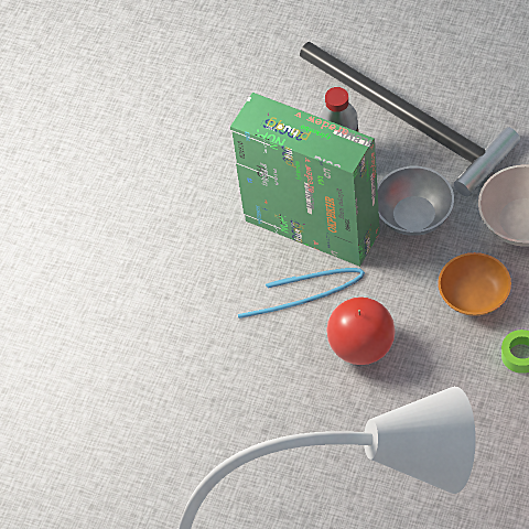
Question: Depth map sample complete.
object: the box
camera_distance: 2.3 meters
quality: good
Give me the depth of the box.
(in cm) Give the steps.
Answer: Distance ≈ 230.0 cm, as given
There's nothing to calculate: the depth is 230.0 cm.
